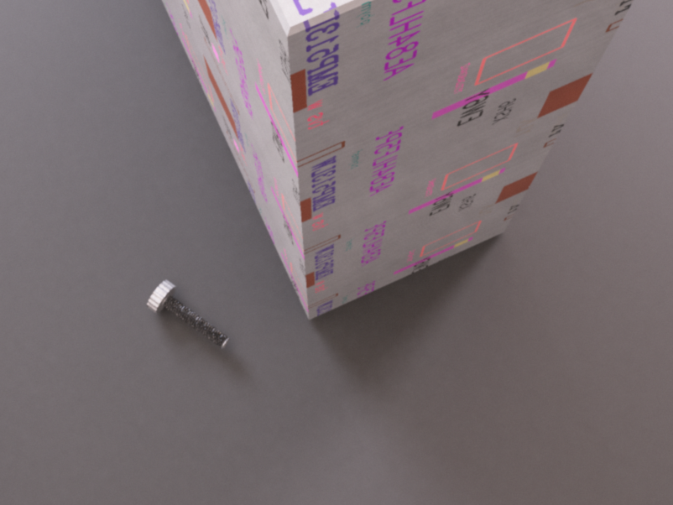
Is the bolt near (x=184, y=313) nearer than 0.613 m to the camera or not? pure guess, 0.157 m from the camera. Yes.
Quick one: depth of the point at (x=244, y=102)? 0.283 m.
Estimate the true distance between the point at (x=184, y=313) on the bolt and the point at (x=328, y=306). 0.041 m.
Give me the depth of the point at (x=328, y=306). 0.385 m.
